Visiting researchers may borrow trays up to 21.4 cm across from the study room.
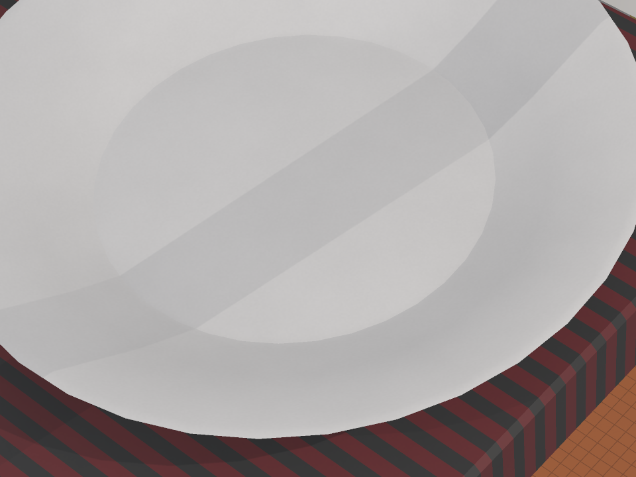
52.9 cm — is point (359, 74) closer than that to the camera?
No

